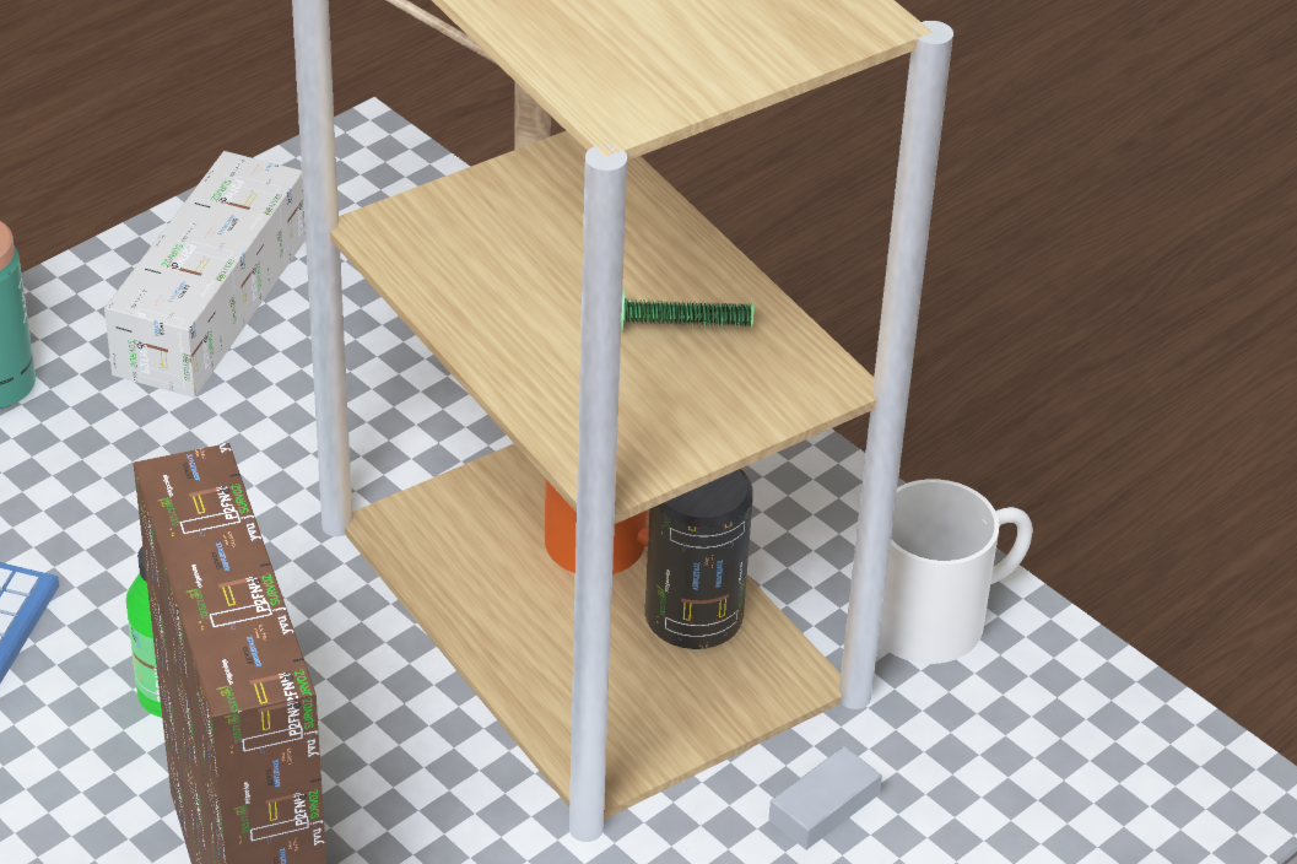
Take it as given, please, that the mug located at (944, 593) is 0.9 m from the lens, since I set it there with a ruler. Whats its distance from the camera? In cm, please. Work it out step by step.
Depth: about 90.0 cm (as stated)
No estimate is needed, so the answer is 90.0 cm.
